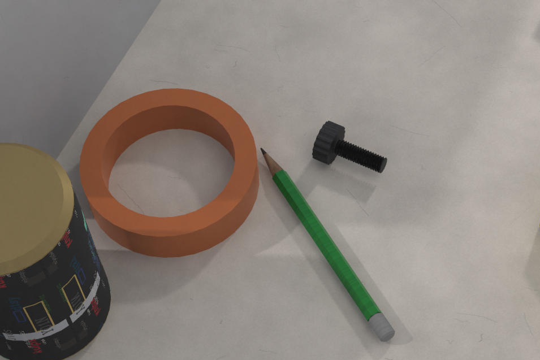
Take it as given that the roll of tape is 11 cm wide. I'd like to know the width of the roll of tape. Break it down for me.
True span = 11.0 cm, as given
Answer: 11.0 cm
